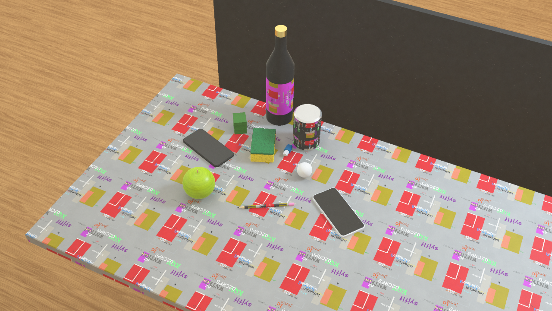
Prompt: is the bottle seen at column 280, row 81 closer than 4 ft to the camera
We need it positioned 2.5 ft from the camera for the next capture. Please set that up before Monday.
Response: no

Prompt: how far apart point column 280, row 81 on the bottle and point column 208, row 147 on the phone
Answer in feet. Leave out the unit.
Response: 0.9

